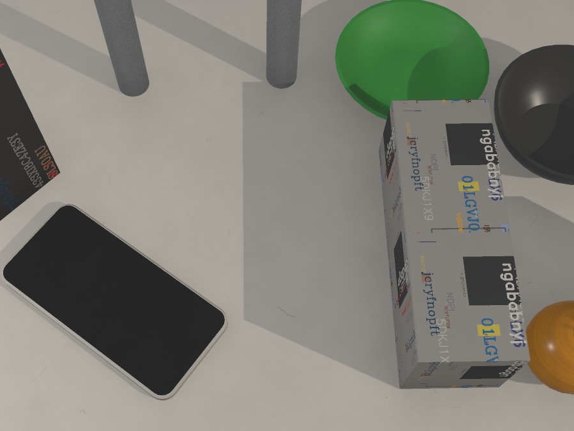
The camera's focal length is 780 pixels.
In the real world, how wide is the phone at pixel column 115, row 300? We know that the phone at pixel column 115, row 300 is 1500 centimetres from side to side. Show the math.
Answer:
1500 centimetres can't be right, so I'll go by the picture.
Distance ~ 55.9 cm
Edges: (81, 342), (146, 256)
Span in pixels = sqrt((146 - 81)**2 + (342 - 256)**2) = 108 px
True span = distance * span in pixels / focal length = 55.9 * 108 / 780 = 7.7 cm
